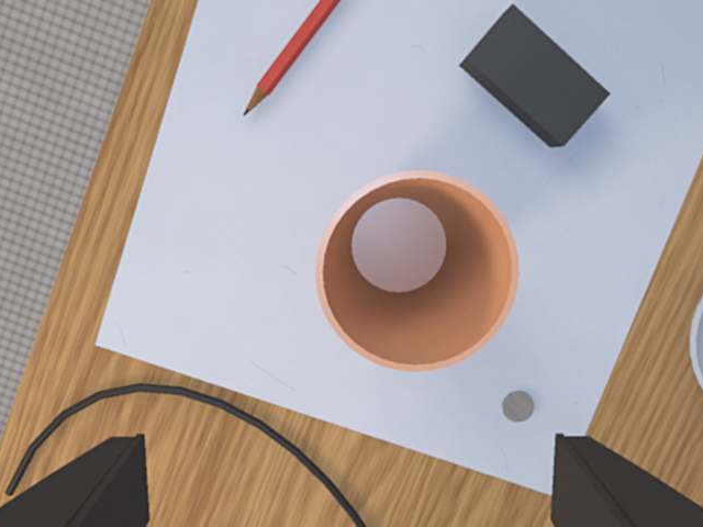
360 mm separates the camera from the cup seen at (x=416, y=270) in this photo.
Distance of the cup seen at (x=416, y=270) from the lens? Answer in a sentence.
The range from the camera to the cup seen at (x=416, y=270) is 360 mm.

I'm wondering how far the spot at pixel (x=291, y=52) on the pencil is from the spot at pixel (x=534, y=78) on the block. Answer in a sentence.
The direct distance between the spot at pixel (x=534, y=78) on the block and the spot at pixel (x=291, y=52) on the pencil works out to 125 mm.

